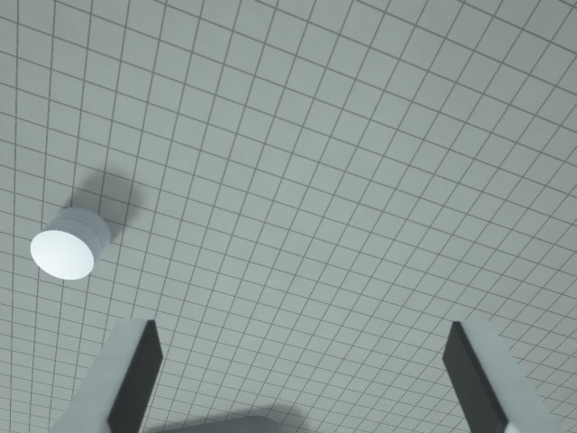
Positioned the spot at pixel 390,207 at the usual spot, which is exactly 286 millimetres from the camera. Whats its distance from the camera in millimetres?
286
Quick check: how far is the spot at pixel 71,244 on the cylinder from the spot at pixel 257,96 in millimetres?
156
